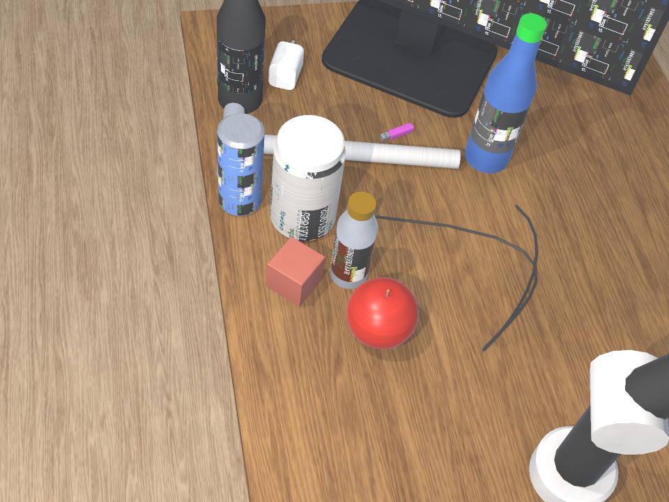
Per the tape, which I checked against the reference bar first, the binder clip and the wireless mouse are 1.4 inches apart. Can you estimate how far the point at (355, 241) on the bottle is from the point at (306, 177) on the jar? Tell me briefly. Looks like 3.5 inches.
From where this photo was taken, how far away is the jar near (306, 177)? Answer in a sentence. It's roughly 40.3 inches from the lens.
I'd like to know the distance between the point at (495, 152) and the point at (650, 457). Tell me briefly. ~16.3 inches
